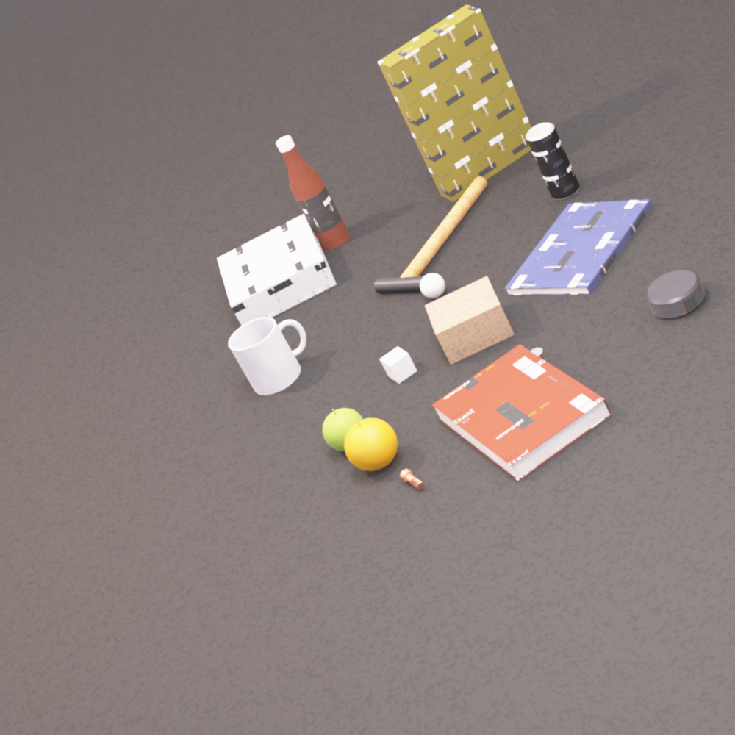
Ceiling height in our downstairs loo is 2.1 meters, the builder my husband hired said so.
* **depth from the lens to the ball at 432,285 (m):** 2.91
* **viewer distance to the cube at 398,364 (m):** 2.76
